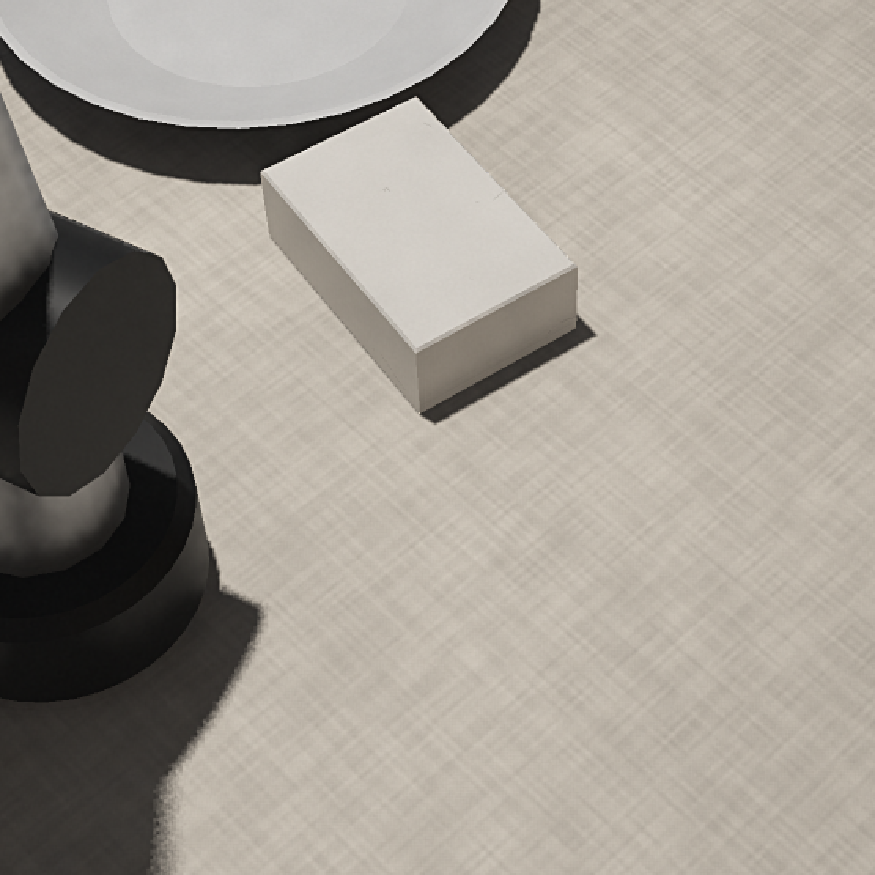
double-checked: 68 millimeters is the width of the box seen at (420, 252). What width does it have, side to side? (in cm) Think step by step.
True size ≈ 6.8 cm (from the question)
There's nothing to calculate: the width is 6.8 cm.
